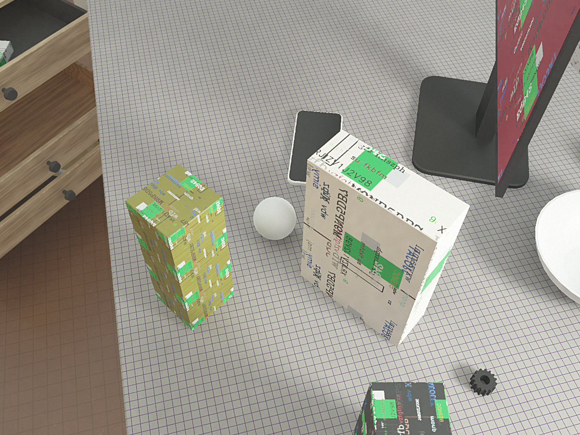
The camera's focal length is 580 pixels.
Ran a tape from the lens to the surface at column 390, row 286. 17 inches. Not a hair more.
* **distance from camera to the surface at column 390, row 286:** 17 inches
